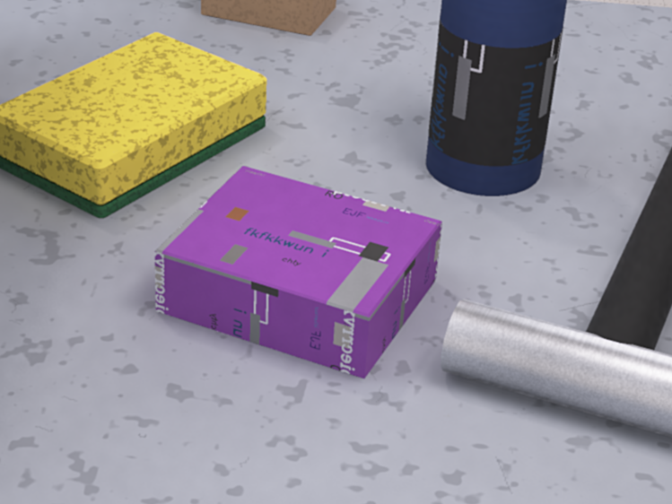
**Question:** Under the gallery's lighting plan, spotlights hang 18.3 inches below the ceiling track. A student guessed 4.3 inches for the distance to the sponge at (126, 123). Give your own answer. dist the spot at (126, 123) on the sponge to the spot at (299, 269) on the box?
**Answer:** 5.2 inches.

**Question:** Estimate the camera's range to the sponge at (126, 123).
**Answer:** 24.6 inches.

